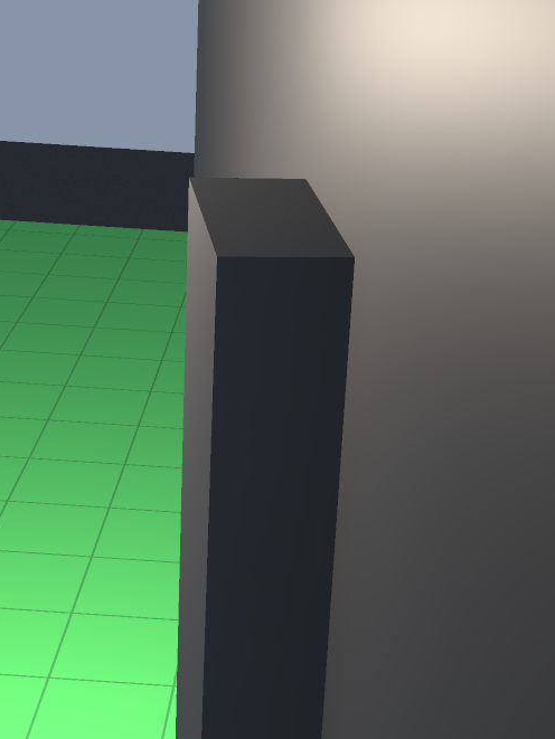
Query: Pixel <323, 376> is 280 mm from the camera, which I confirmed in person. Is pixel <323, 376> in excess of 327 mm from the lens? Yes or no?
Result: No.
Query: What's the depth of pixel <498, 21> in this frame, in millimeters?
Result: It's 190 mm away.
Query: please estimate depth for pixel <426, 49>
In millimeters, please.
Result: Depth: 225 mm.
